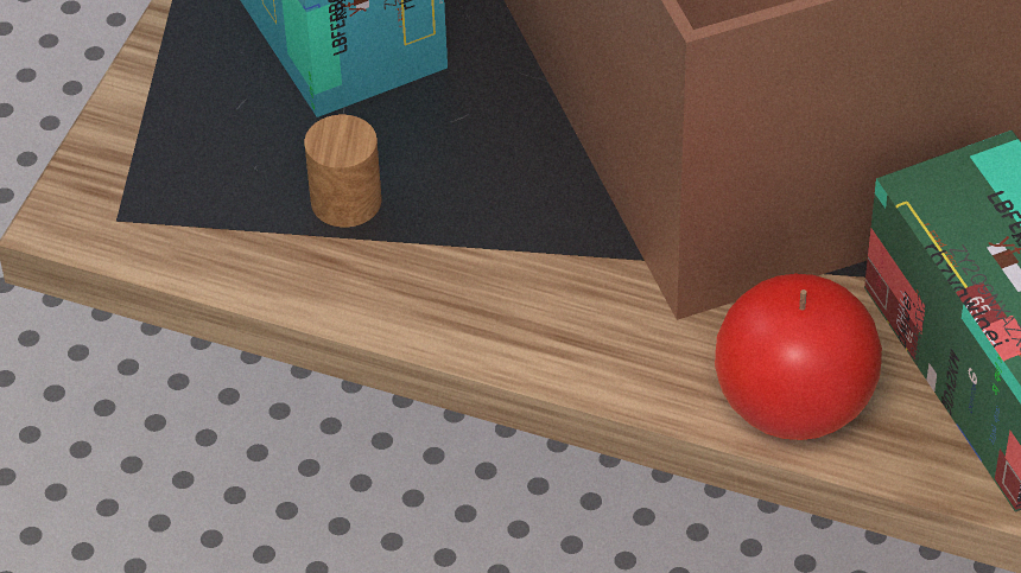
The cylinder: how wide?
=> I'd estimate 0.03m.
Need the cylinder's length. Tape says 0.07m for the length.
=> 0.07m end to end.
